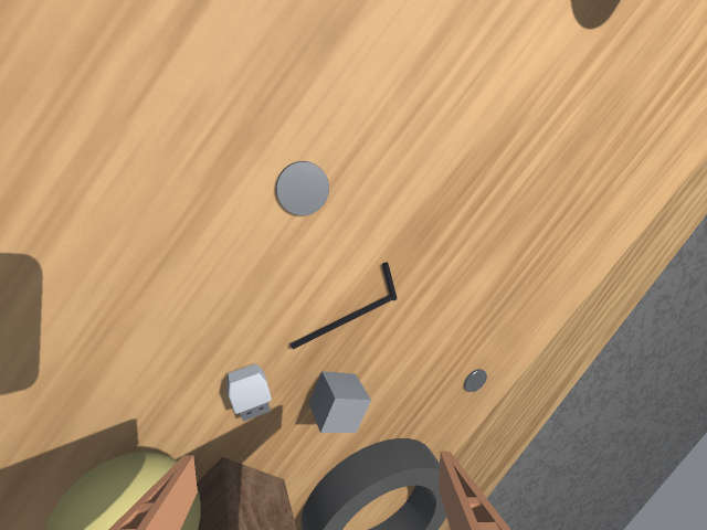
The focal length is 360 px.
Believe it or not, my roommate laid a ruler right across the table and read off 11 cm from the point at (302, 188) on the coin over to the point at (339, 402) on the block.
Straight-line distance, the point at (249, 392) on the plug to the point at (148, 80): 13.8 cm.
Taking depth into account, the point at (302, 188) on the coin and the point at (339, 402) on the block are 11 cm apart.
